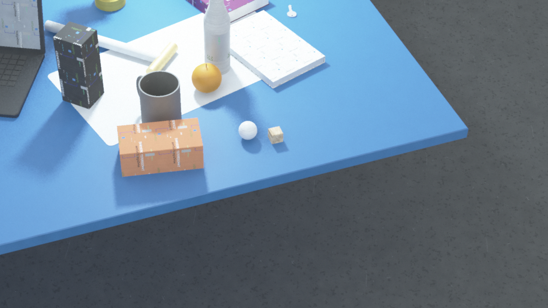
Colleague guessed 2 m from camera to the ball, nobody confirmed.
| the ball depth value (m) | 2.14 |
